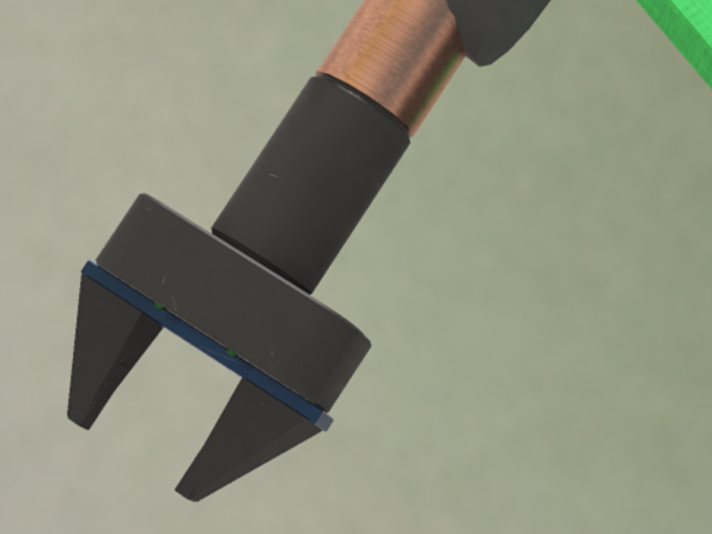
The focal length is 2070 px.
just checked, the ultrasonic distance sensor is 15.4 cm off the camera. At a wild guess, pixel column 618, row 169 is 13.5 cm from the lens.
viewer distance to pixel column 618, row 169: 187.6 cm
